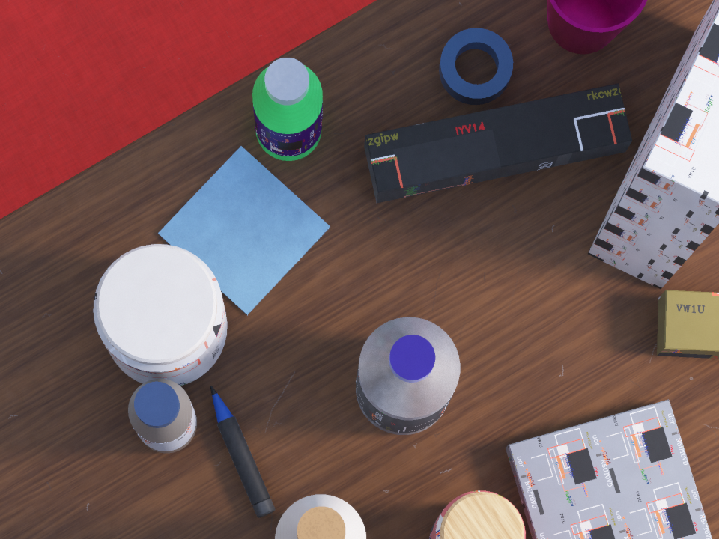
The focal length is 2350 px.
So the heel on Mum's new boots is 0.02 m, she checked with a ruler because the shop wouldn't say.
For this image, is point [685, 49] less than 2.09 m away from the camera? yes
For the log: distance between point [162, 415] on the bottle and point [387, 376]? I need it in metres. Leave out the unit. 0.15
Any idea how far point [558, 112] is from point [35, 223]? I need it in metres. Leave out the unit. 0.39
